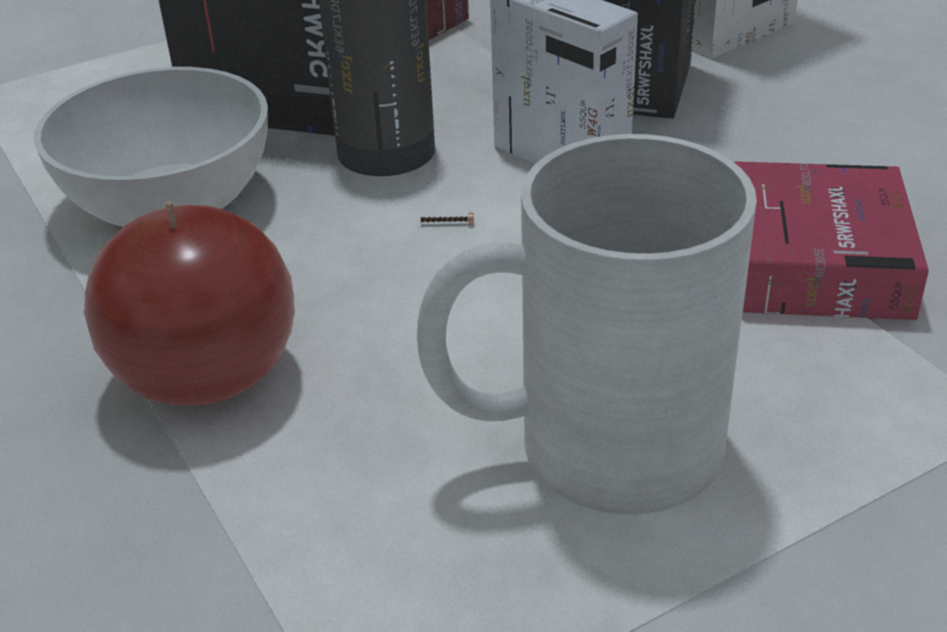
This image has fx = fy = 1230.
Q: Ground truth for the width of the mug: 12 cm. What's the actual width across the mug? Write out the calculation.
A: Actual span ≈ 12.0 cm (from the question)
So the width is 12.0 cm.
